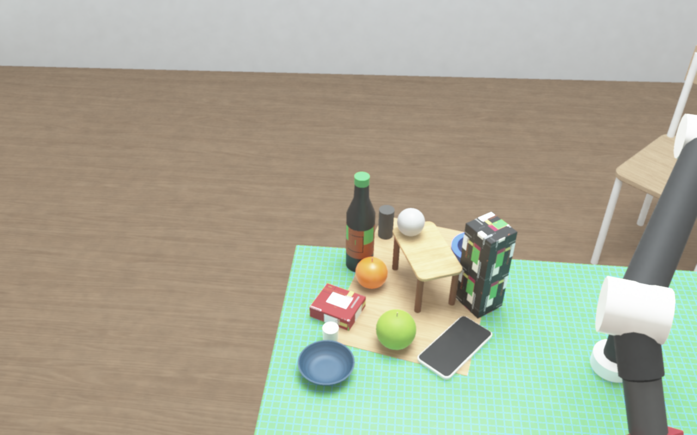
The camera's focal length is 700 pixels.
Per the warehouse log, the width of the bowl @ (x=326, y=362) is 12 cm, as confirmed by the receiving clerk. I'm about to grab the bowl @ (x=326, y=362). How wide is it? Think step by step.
Real span = 12.0 cm (your figure)
There's nothing to calculate: the width is 12.0 cm.
